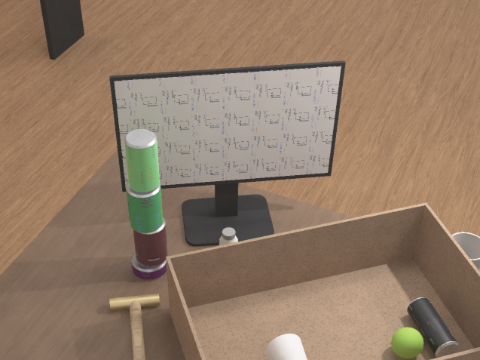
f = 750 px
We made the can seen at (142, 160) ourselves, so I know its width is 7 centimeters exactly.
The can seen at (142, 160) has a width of 7 centimeters.
